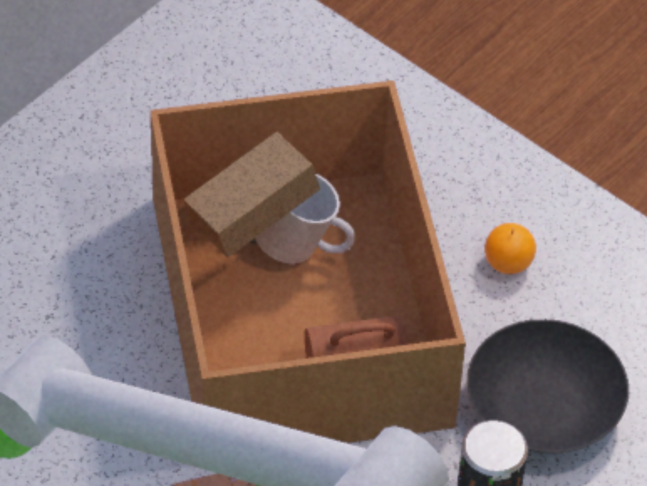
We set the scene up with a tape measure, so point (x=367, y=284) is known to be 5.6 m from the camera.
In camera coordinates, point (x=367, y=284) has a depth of 5.6 m.
